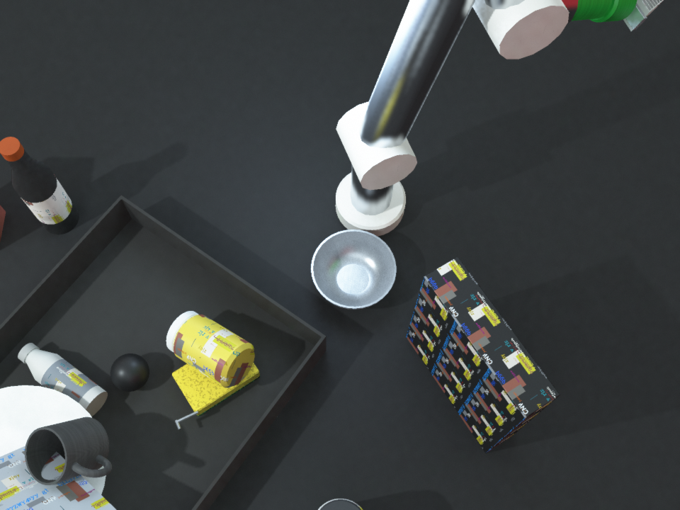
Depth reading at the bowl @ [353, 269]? about 1.274m
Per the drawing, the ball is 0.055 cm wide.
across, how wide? Roughly 0.055m. The 0.055 cm figure must have the wrong number or unit.
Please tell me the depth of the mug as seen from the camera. about 1.025m
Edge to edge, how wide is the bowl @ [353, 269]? about 0.13m
